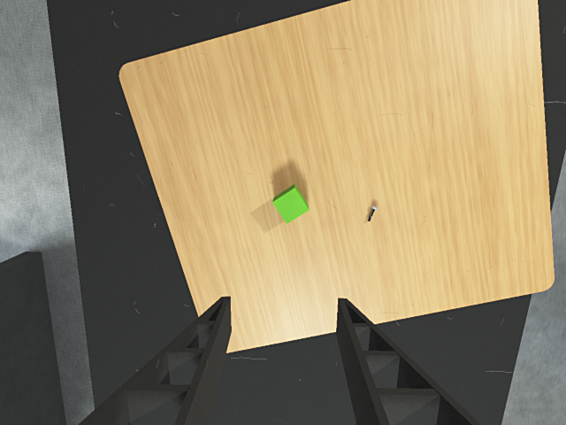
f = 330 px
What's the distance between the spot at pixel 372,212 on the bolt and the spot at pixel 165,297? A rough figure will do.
The distance is about 26 centimetres.

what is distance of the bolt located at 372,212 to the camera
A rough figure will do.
It's about 36 centimetres away.

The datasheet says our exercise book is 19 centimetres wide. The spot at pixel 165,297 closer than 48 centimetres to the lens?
yes

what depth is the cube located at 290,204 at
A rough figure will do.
I'd estimate 33 centimetres.

